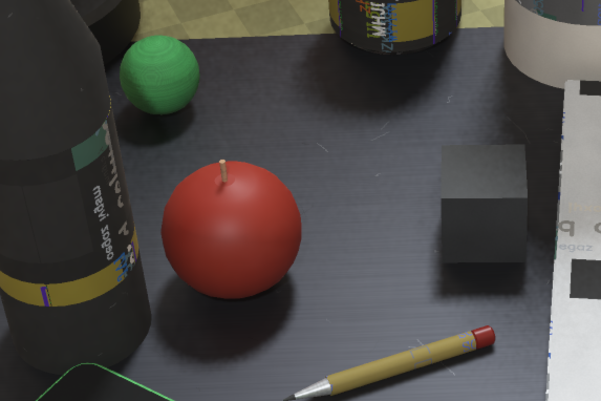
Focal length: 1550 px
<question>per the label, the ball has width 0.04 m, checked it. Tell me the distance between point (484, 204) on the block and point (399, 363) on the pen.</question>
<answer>around 0.086 m</answer>
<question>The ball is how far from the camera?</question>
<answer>around 0.79 m</answer>
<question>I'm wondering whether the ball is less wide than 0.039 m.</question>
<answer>no</answer>
